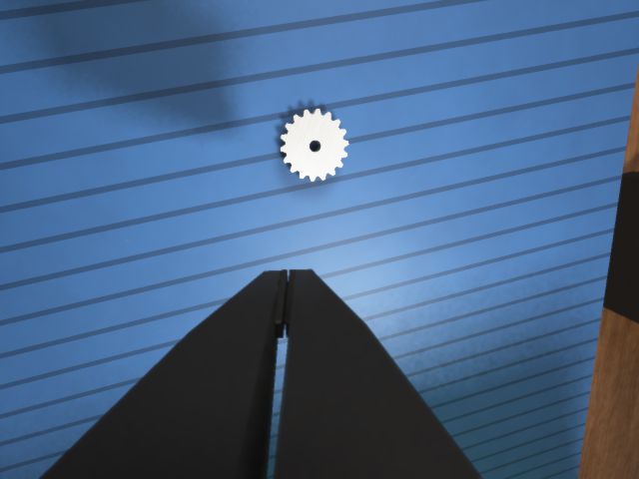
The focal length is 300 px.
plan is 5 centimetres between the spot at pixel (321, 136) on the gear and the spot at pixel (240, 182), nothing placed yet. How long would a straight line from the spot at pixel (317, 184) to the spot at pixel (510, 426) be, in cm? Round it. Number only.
33

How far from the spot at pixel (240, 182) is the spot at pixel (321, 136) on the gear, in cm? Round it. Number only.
6

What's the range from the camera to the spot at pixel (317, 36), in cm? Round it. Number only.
18

